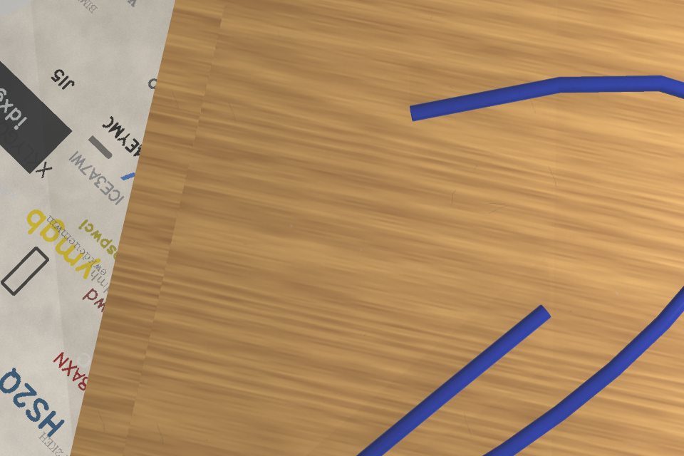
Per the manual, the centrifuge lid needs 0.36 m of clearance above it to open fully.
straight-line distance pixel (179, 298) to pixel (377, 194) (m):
0.069
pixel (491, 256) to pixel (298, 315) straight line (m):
0.062
